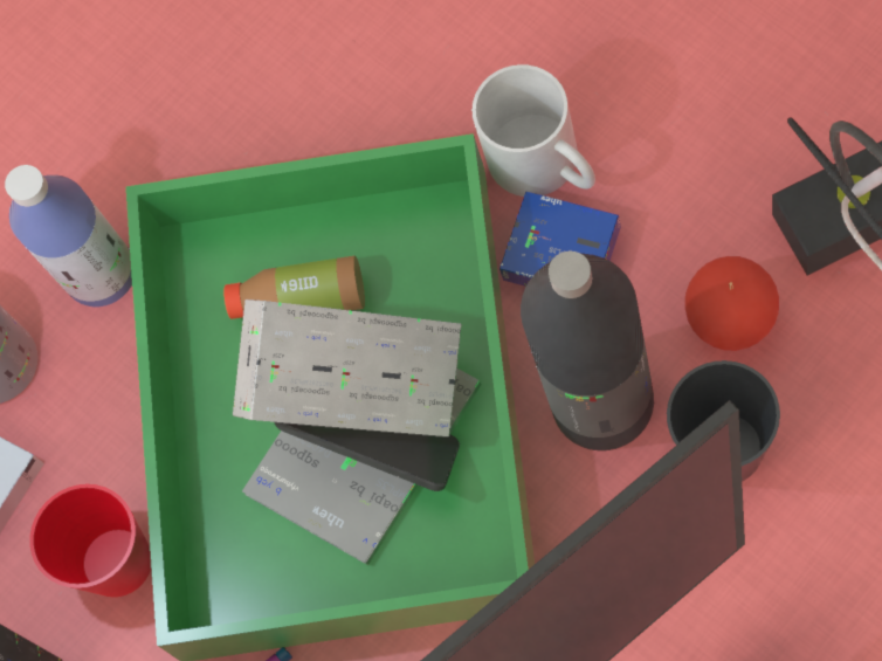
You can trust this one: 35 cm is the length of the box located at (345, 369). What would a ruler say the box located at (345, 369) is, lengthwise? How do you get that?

Actual span = 35.0 cm (given)
No estimate is needed, so the answer is 35.0 cm.
